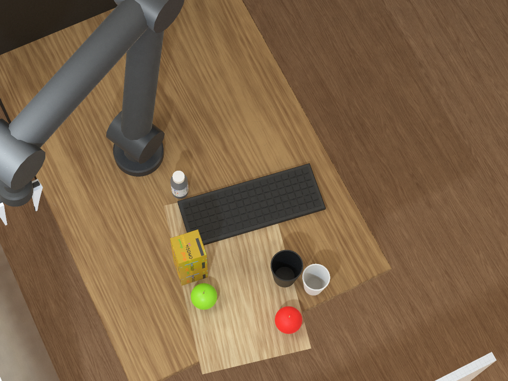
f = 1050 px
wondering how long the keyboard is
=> 36 centimeters.
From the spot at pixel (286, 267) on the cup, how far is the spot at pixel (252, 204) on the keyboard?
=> 18 centimeters.
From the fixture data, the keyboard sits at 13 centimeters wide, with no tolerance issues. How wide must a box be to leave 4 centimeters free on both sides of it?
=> 21 centimeters.
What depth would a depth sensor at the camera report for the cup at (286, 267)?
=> 266 centimeters.
